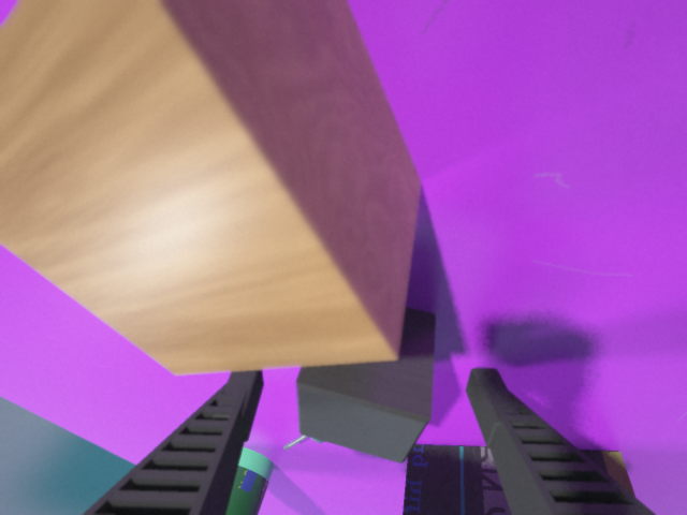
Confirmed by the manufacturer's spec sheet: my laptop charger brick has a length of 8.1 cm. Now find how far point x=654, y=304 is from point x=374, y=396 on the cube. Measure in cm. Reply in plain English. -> approx 9.1 cm
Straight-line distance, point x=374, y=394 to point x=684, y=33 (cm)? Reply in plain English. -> The distance is about 10.7 cm.
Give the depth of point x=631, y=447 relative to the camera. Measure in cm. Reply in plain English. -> Roughly 15.8 cm.
